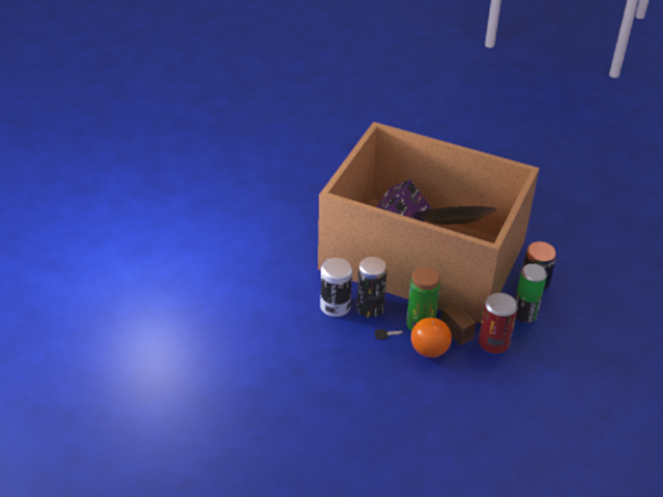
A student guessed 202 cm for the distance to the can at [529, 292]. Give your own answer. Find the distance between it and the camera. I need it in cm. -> 212 cm
